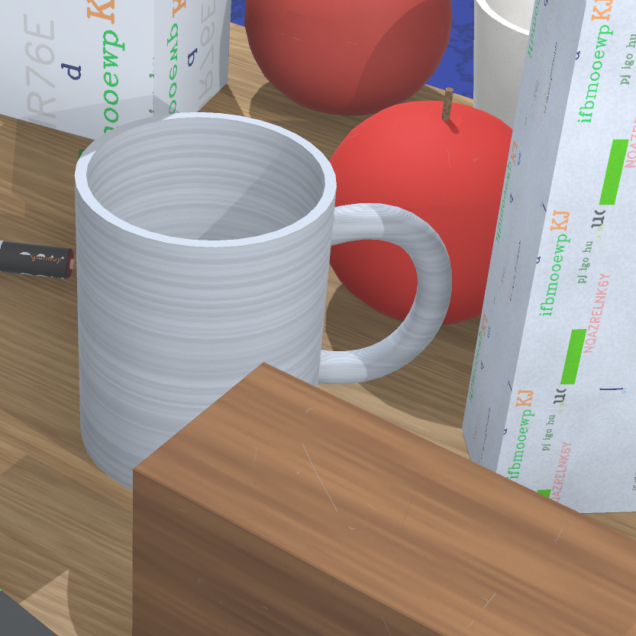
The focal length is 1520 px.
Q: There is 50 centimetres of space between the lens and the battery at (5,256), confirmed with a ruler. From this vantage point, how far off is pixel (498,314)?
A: Approx. 41.4 centimetres.
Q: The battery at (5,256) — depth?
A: 50 centimetres.
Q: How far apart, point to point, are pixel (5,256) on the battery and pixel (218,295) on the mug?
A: Approx. 14.2 centimetres.
